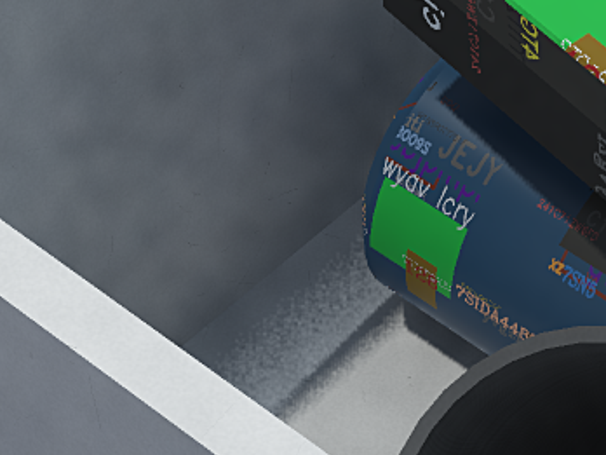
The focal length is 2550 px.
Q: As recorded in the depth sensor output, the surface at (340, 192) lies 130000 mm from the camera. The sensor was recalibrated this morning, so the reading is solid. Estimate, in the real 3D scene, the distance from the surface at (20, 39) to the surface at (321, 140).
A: Around 132 mm.
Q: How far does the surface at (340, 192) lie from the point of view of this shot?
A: 130000 mm can't be right. It looks like about 653 mm.
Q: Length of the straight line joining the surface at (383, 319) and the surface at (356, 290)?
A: The distance is about 12 mm.
